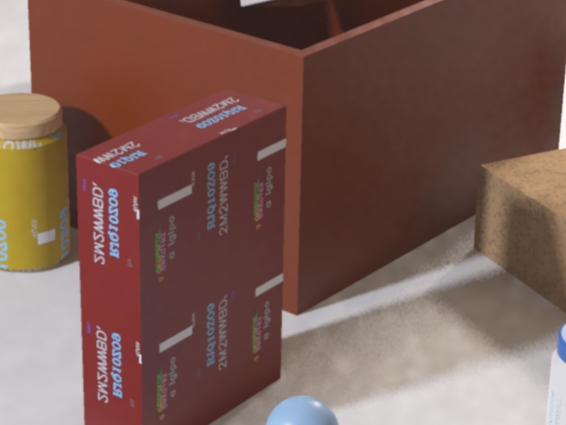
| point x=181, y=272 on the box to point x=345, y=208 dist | 276 mm |
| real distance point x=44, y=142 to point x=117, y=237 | 307 mm |
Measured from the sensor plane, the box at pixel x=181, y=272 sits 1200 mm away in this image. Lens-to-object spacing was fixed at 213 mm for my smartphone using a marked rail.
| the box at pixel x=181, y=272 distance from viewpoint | 1200 mm |
